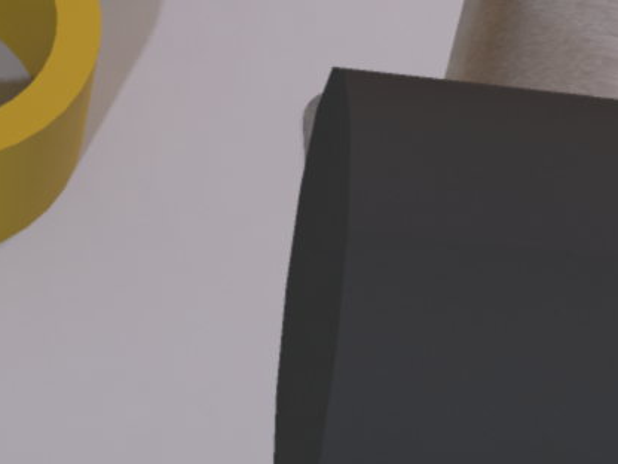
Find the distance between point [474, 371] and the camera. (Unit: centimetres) 44.7
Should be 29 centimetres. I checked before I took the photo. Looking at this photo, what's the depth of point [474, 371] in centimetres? 29
